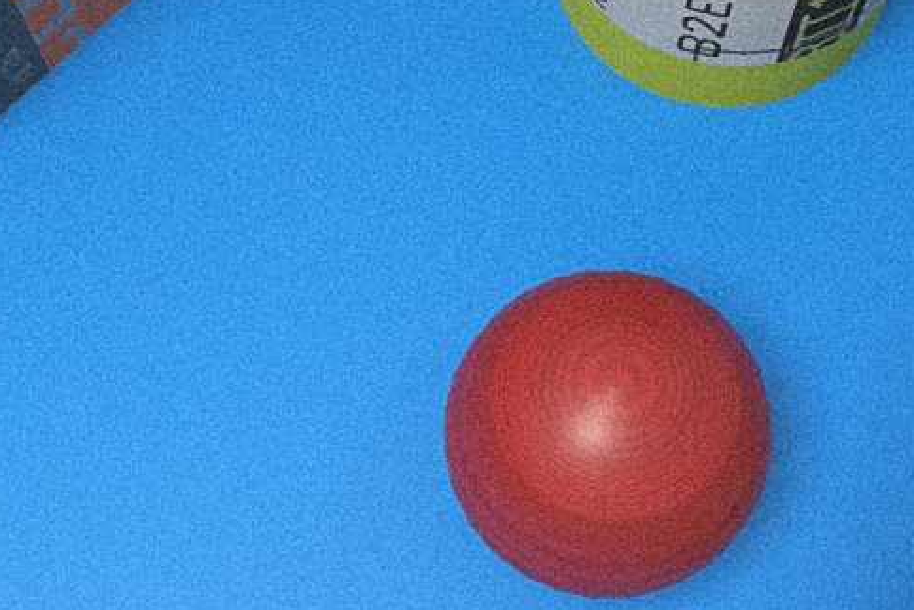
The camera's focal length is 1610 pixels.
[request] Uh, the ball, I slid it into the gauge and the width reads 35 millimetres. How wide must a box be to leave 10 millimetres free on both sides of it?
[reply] 55 millimetres
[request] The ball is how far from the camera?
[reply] 163 millimetres
